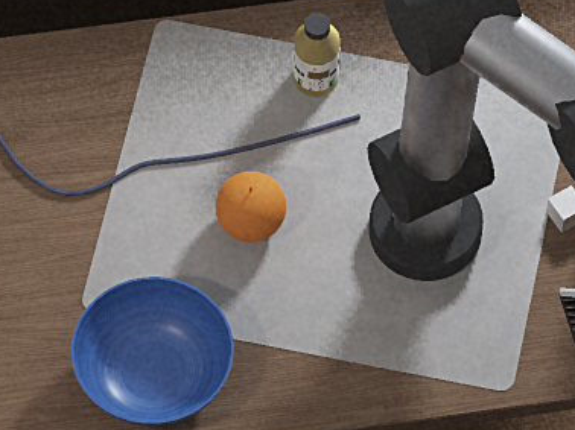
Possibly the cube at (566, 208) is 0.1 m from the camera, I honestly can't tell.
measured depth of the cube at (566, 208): 4.4 m
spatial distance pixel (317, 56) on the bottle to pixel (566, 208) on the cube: 0.3 m
